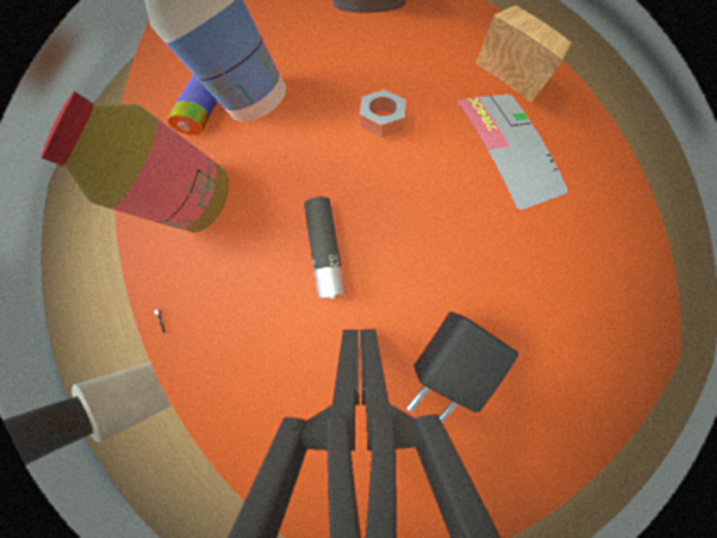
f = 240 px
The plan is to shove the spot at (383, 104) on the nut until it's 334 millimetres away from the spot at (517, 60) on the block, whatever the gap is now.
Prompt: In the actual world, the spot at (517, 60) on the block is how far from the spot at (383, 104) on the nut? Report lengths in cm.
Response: 11.2cm

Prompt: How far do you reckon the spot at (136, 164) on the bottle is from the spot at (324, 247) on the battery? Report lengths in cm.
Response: 9.8cm

